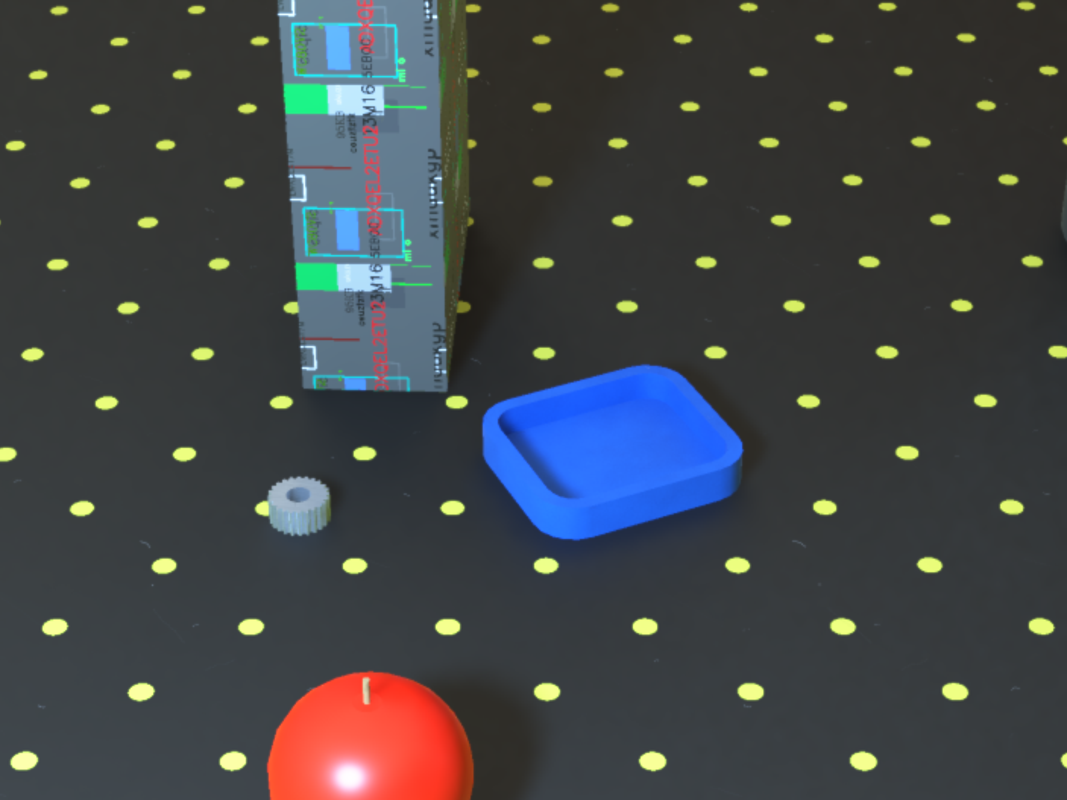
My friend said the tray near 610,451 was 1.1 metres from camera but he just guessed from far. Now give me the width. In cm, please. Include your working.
Depth ≈ 111.0 cm
Edge pixels: (501, 481), (722, 422)
Apparent size = √((722 − 501)² + (481 − 422)²) = 229 px
Focal length ≈ 2590 px
True size = depth × apparent size / focal length = 111.0 × 229 / 2590 = 9.8 cm
